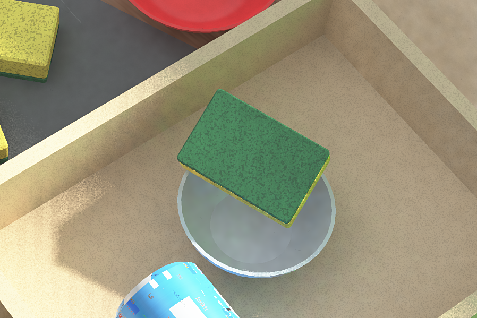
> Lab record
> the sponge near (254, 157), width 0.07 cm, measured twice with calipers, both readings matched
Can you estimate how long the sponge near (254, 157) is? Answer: approx. 0.1 meters
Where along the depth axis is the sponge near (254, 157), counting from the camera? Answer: approx. 1.22 meters
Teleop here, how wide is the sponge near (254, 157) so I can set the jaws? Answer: It looks closer to 0.07 meters, so I'd double-check that 0.07 cm.
